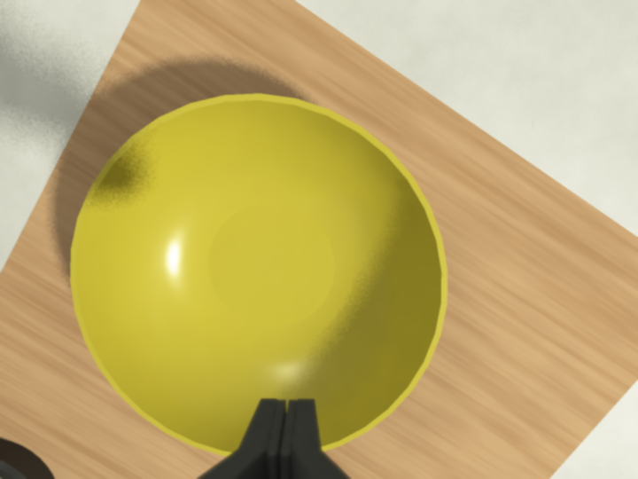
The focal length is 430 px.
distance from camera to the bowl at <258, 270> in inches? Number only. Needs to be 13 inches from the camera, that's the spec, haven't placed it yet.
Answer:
10.8
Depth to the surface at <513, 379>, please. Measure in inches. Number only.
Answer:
11.1
